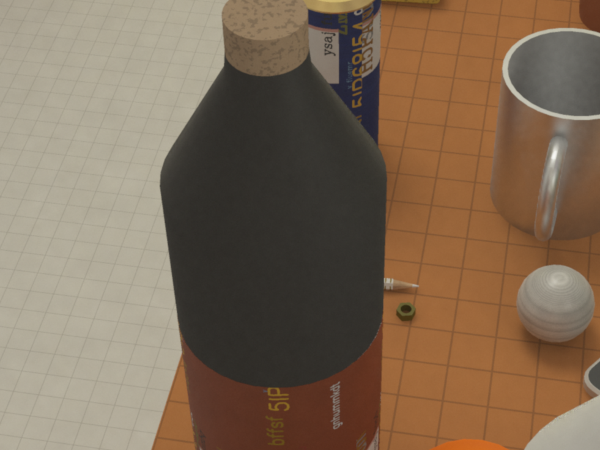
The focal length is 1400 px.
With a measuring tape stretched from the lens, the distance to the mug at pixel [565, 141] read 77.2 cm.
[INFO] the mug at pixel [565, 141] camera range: 77.2 cm.
